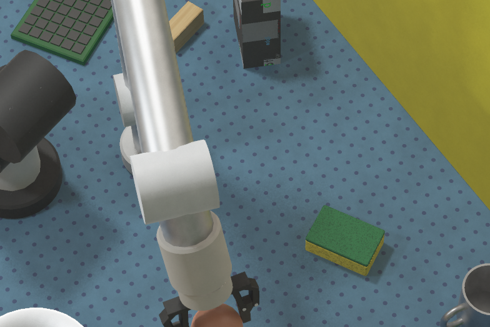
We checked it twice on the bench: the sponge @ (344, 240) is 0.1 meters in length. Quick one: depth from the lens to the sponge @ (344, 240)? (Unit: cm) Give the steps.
True span ≈ 10.0 cm (from the question)
Edges: (312, 225), (376, 254)
Span in the image = √((376 - 312)² + (254 - 225)²) = 70 px
Focal length ≈ 1470 px
Depth = focal length × true span / span in the image = 1470 × 10.0 / 70 = 210.0 cm
